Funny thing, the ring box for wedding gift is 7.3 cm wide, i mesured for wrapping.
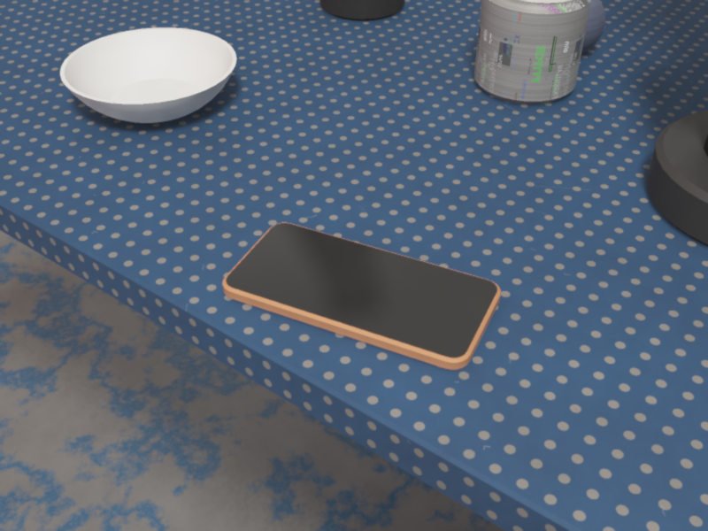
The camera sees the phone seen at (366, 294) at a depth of 47.1 cm.
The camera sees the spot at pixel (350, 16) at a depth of 78.6 cm.
